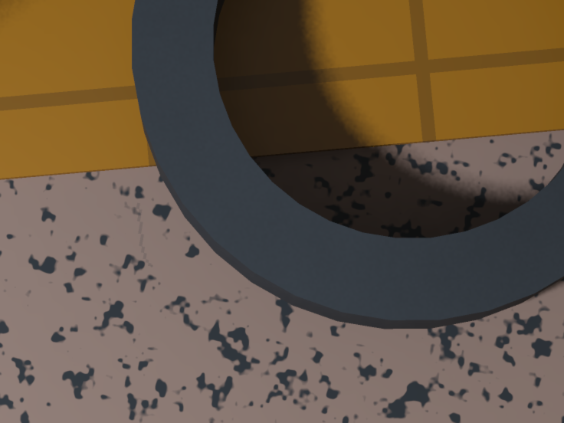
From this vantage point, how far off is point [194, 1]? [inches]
21.3

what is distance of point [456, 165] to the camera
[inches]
22.3

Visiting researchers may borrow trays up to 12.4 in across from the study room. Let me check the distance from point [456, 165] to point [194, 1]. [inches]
2.6

